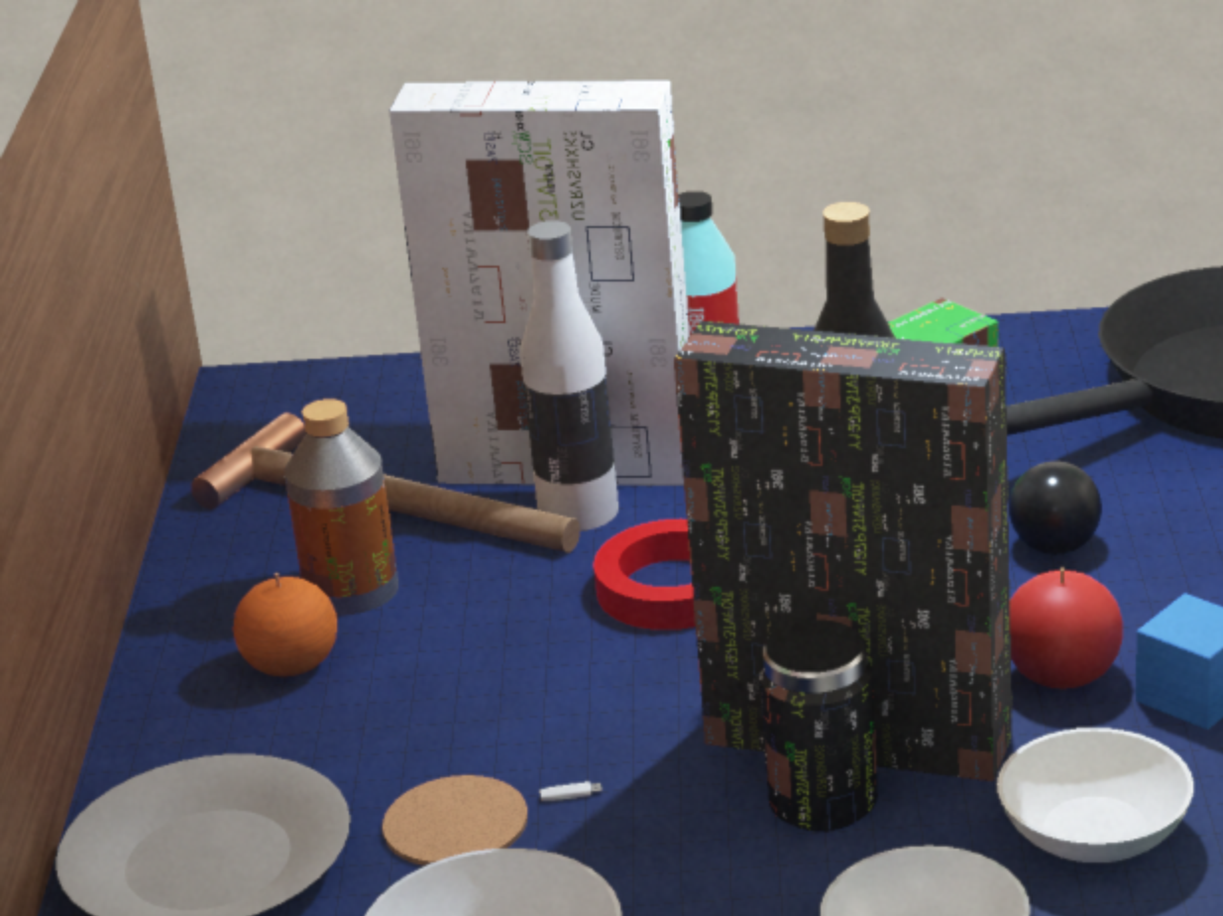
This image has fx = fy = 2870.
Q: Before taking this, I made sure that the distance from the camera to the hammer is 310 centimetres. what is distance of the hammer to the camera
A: The depth of the hammer is 310 centimetres.
